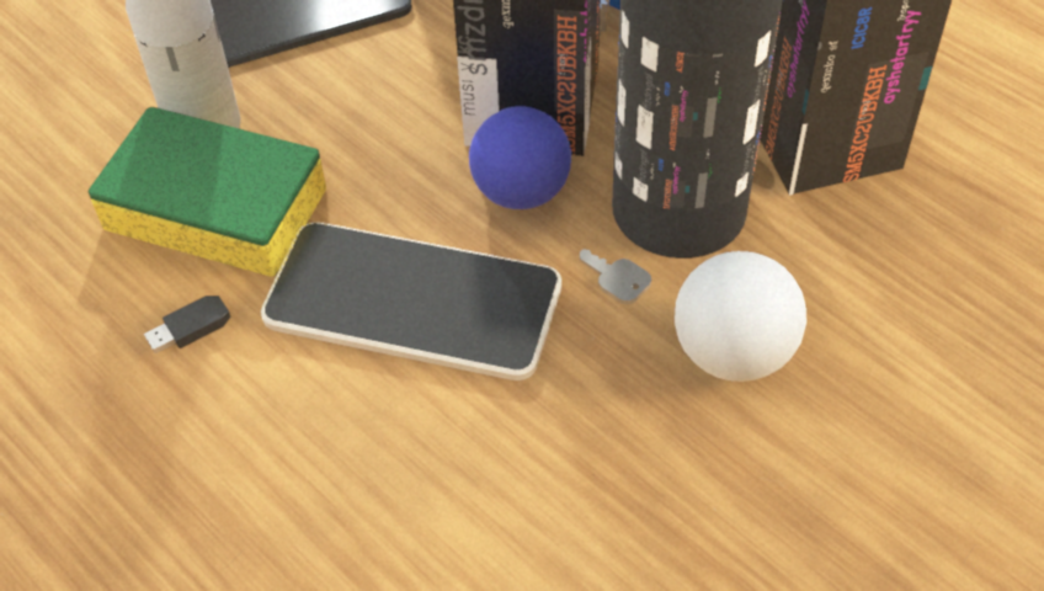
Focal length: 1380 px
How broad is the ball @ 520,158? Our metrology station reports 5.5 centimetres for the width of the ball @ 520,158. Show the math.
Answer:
Real span ≈ 5.5 cm (given)
There's nothing to calculate: the width is 5.5 cm.
